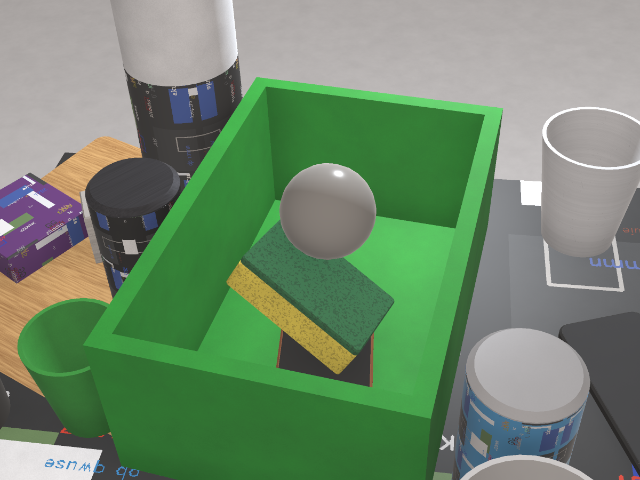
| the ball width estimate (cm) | 6.5 |
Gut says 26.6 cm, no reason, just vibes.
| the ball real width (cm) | 6.5 |
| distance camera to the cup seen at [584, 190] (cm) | 65 |
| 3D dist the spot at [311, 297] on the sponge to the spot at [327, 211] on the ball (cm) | 6.3 |
